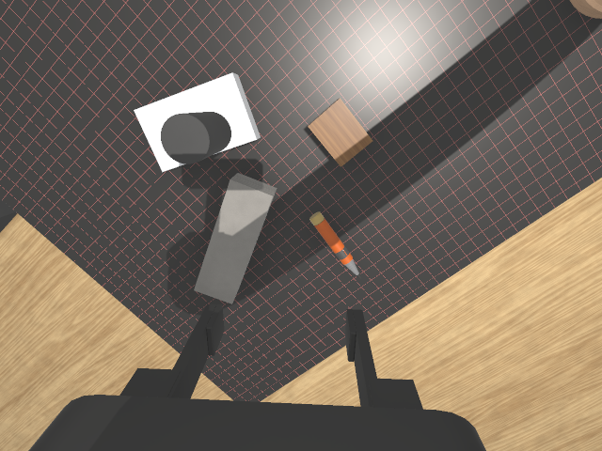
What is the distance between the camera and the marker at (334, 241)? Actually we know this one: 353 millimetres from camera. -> 353 millimetres
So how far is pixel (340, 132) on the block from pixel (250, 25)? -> 123 millimetres
